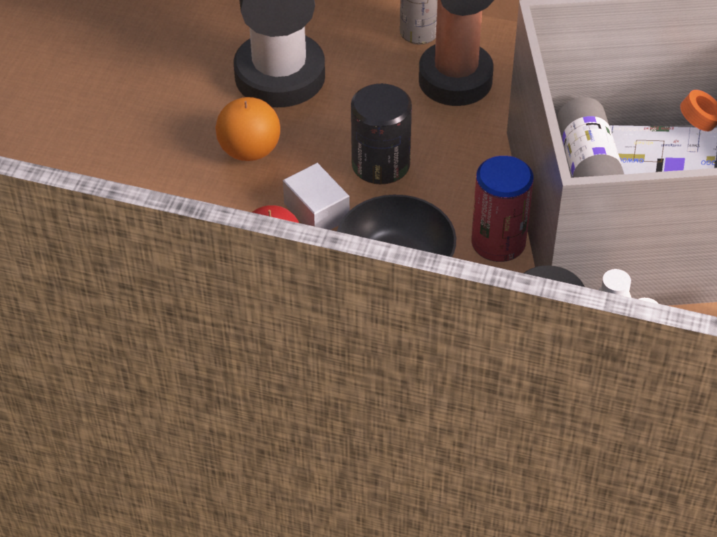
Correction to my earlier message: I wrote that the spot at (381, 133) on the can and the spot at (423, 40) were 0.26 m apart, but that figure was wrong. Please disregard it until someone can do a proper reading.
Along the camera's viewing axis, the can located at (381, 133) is 1.84 m out.
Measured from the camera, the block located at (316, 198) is 1.84 m away.
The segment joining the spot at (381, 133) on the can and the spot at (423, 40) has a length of 0.28 m.
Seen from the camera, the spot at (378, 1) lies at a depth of 2.14 m.
